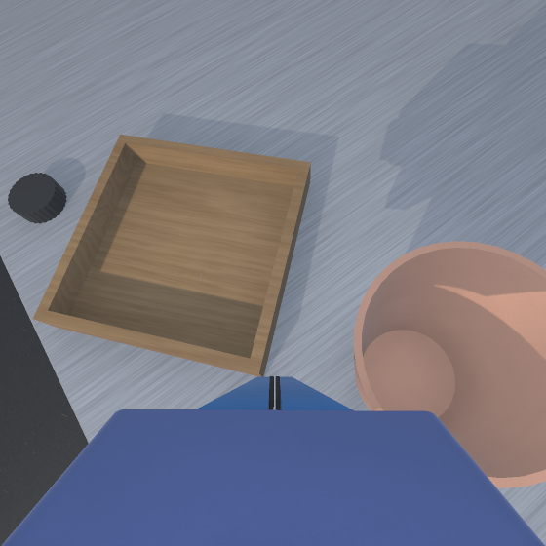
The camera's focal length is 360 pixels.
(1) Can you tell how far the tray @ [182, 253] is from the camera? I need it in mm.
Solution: 269 millimetres.
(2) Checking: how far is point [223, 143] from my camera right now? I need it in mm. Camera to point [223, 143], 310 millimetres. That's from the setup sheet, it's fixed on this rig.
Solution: 310 millimetres.
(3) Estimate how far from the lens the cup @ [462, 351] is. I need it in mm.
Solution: 214 millimetres.
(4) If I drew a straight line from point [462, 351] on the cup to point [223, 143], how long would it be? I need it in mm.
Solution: 239 millimetres.
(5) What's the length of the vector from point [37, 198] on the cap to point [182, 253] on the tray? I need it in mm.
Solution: 126 millimetres.
